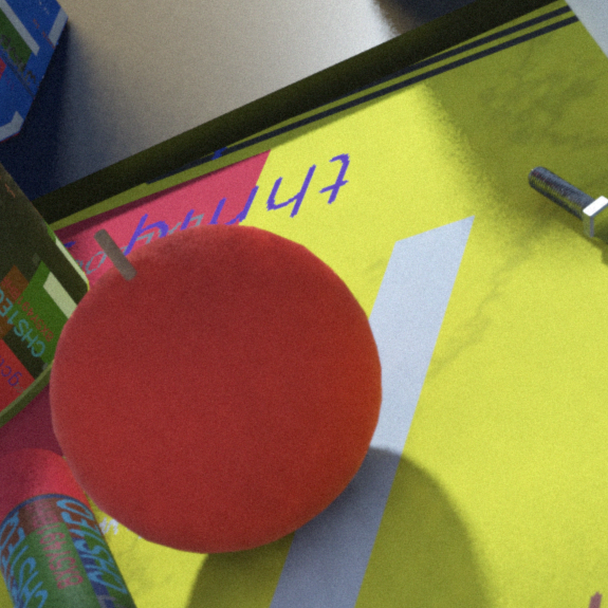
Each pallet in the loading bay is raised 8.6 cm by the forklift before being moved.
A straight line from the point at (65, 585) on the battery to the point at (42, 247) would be 13.4 cm long.
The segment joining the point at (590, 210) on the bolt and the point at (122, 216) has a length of 17.2 cm.
